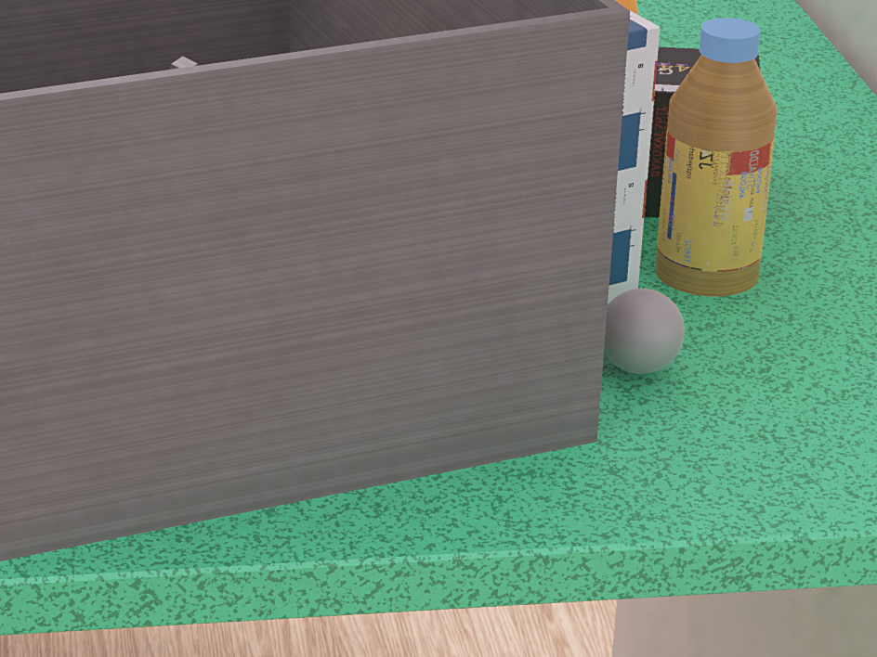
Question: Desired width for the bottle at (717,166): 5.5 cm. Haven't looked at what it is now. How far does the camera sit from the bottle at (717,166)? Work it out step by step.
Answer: Actual span ≈ 5.5 cm
Edge pixels: (665, 151), (771, 162)
Span in the image = √((771 - 665)² + (162 - 151)²) = 107 px
Focal length ≈ 2410 px
Distance from the camera = focal length × actual span / span in the image = 2410 × 5.5 / 107 = 123.9 cm
